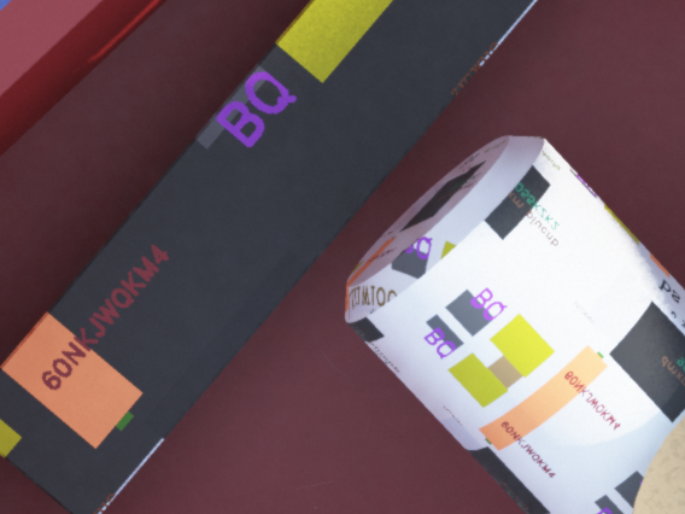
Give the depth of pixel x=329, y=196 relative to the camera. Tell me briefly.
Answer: Measured from the camera, pixel x=329, y=196 is 25.3 inches away.
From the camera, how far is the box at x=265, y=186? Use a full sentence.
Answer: Relative to the camera, the box at x=265, y=186 sits at a depth of 25.3 inches.
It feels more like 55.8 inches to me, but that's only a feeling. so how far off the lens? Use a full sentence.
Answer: The distance from the camera to the box at x=265, y=186 is 25.3 inches.
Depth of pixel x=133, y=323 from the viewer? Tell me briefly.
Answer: The depth at pixel x=133, y=323 is 25.3 inches.
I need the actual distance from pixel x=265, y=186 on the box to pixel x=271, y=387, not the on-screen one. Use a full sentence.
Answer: From pixel x=265, y=186 on the box to pixel x=271, y=387 it is 2.7 inches.
